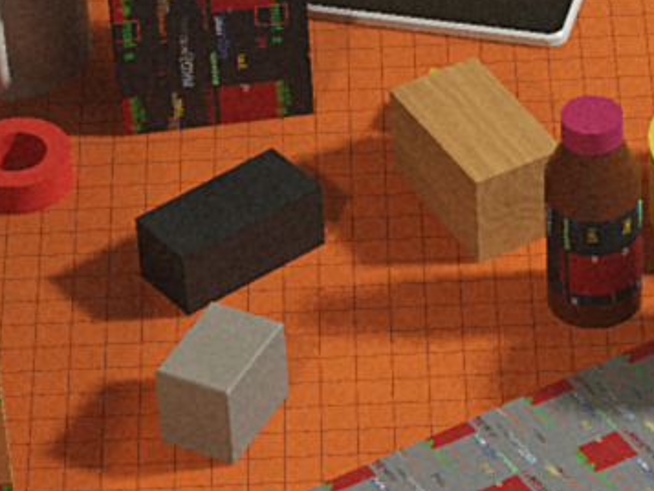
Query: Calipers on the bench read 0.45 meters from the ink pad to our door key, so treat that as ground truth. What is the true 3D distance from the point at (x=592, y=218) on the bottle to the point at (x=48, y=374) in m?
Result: Approx. 0.3 meters.
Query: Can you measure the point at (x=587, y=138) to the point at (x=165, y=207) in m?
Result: Approx. 0.2 meters.
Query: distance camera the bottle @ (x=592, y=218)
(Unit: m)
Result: Approx. 2.2 meters.
